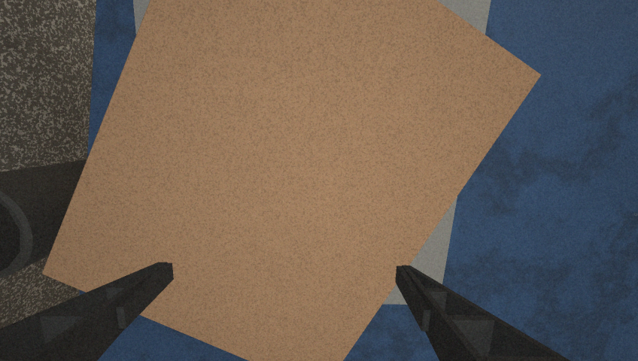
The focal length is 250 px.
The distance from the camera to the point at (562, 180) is 9.4in.
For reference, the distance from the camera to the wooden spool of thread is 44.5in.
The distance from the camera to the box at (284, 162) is 5.9in.
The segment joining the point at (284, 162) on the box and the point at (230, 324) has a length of 4.6in.
